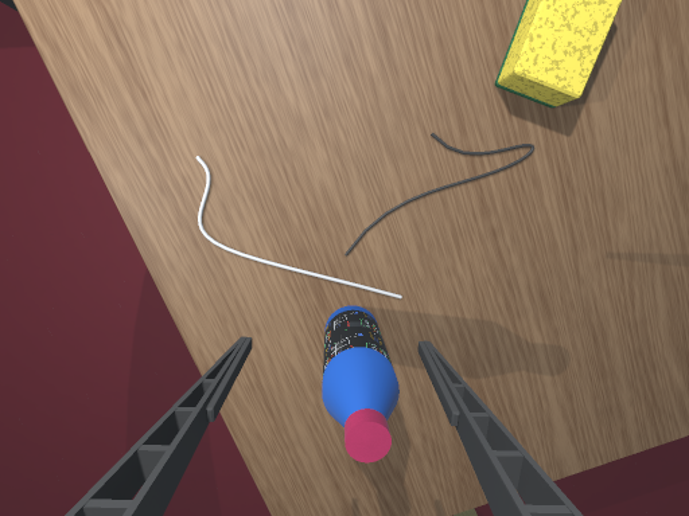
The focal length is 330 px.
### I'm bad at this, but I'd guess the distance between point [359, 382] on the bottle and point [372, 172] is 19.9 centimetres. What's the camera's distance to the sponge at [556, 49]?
29.7 centimetres

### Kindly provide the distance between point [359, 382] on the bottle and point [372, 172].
21.3 centimetres

